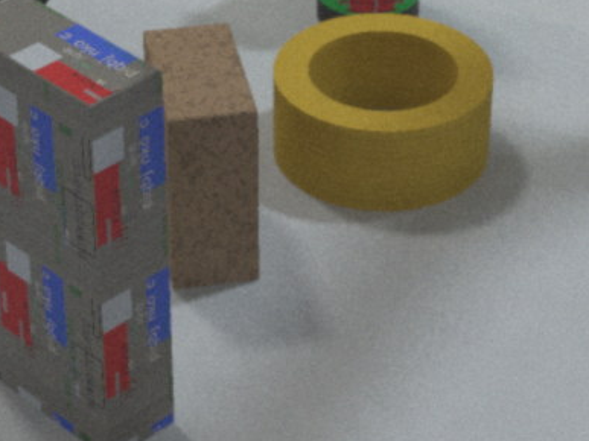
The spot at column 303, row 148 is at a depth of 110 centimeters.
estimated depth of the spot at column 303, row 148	110 centimeters.
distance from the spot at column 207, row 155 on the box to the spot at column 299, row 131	10 centimeters.
